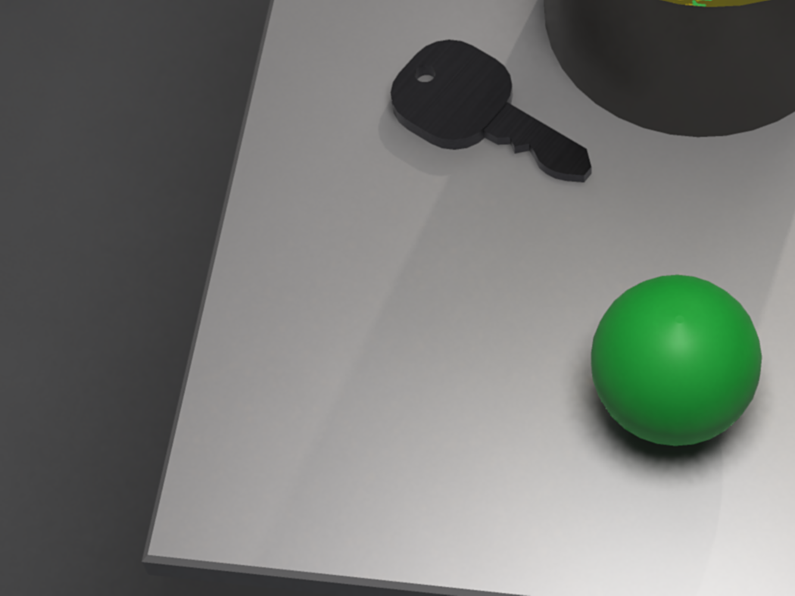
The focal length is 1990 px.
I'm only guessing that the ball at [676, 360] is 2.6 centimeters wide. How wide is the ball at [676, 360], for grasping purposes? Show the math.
Distance ≈ 32.8 cm
Edge pixels: (592, 350), (760, 370)
Apparent span = √((760 − 592)² + (370 − 350)²) = 169 px
True span = distance × apparent span ÷ focal length = 32.8 × 169 ÷ 1990 = 2.8 cm
